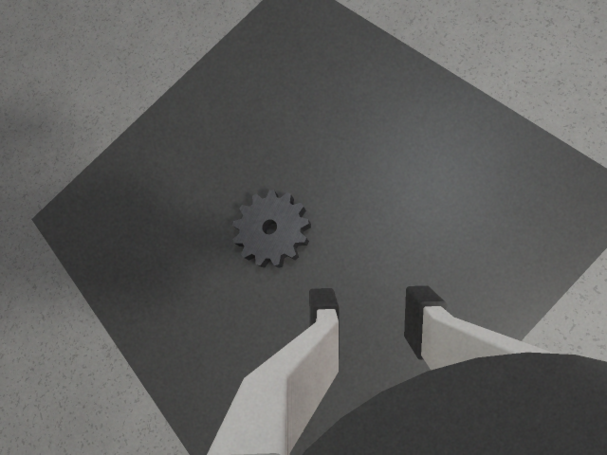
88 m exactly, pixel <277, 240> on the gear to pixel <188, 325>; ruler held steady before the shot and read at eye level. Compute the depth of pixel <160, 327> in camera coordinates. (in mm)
Approximately 257 mm
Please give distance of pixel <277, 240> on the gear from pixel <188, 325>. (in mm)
It looks closer to 88 mm, so I'd double-check that 88 m.
